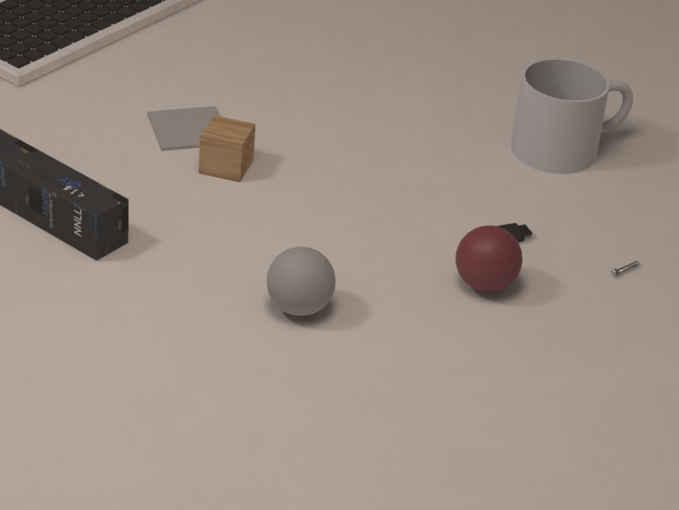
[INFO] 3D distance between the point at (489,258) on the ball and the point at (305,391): 0.2 meters
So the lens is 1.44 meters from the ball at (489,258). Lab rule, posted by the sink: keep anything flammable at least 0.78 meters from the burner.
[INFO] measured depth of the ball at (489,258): 1.44 meters
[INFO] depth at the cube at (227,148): 1.57 meters
